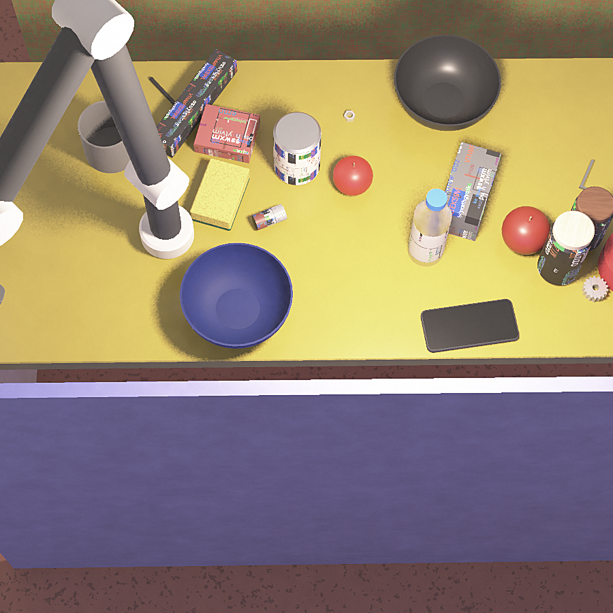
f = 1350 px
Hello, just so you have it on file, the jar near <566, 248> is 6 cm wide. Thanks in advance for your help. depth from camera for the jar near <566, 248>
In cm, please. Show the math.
Actual size ≈ 6.0 cm (as stated)
Endpoints: (546, 238), (585, 256)
Size in pixels = √((585 - 546)² + (256 - 238)²) = 43 px
Depth = focal length · actual size / size in pixels = 1350 · 6.0 / 43 = 188.4 cm
